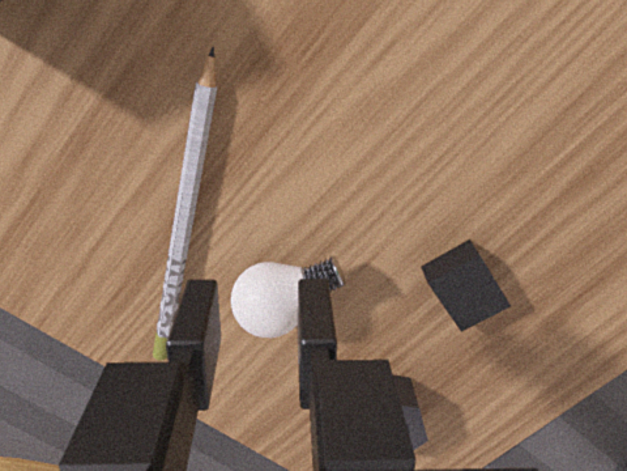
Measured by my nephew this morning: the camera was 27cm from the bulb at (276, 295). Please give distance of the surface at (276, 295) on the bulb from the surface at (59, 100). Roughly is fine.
15cm

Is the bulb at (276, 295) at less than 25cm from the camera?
no

